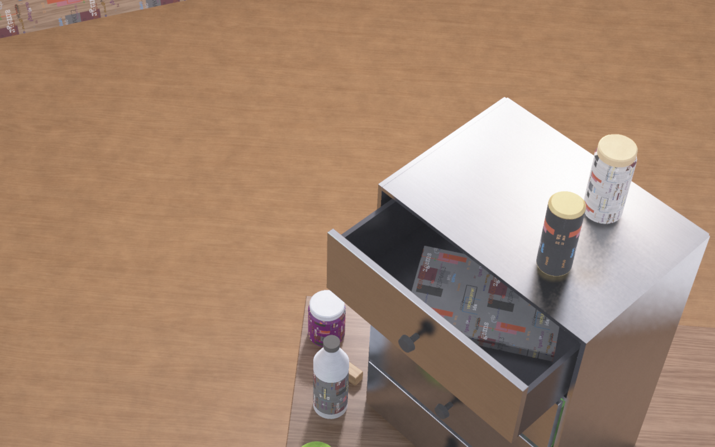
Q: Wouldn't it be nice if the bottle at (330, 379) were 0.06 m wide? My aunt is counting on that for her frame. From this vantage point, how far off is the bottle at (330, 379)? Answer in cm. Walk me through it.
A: Actual size ≈ 6.3 cm
Endpoints: (313, 377), (348, 377)
Apparent size = 348 - 313 = 35 px
Focal length ≈ 1260 px
Depth = focal length × actual size / apparent size = 1260 × 6.3 / 35 = 226.8 cm
